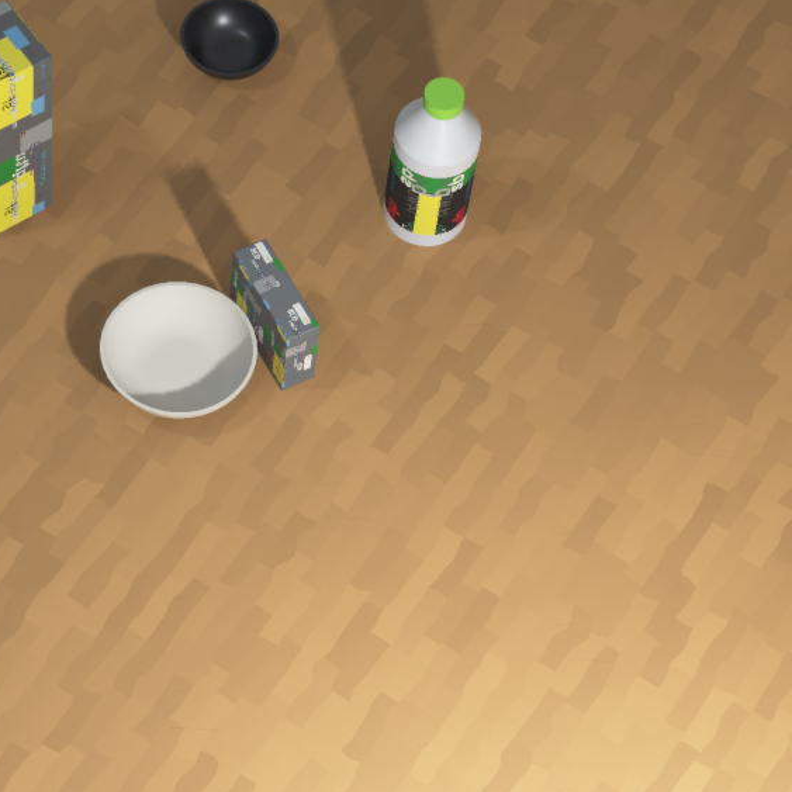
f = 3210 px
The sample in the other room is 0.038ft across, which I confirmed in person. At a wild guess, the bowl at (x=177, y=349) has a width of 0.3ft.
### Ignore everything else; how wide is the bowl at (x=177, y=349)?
Roughly 0.4ft.

